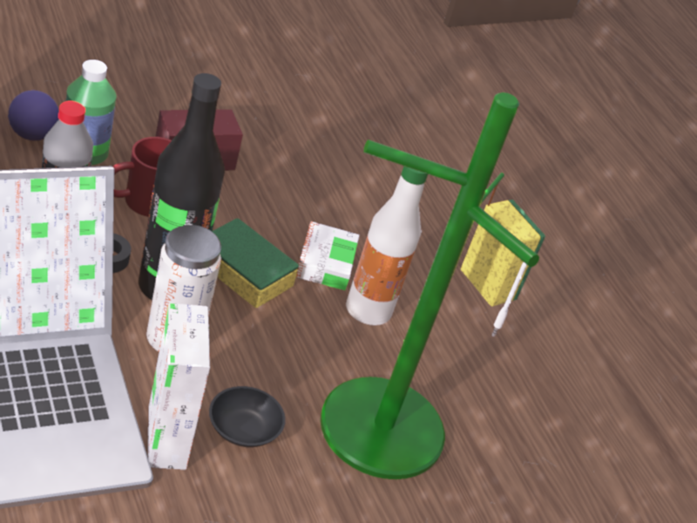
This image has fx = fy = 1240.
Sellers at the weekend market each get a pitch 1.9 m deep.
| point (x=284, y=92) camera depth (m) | 1.9 |
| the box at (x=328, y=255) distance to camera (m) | 1.6 |
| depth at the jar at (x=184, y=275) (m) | 1.3 |
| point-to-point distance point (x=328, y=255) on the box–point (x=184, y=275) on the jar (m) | 0.3 |
